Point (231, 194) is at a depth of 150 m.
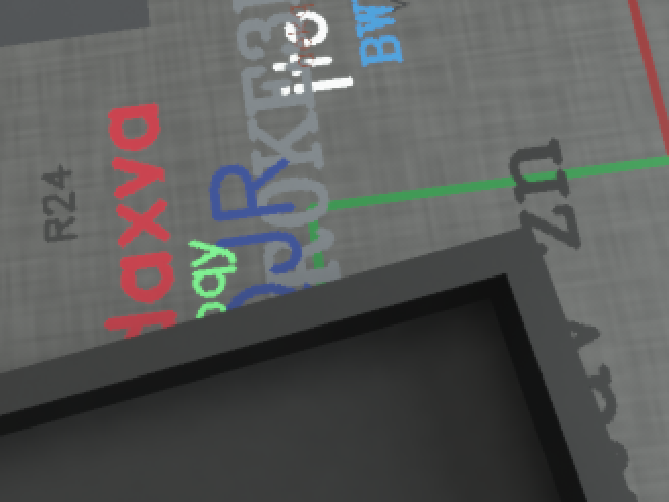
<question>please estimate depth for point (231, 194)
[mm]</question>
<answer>Roughly 150 millimetres. The 150 m figure must have the wrong number or unit.</answer>
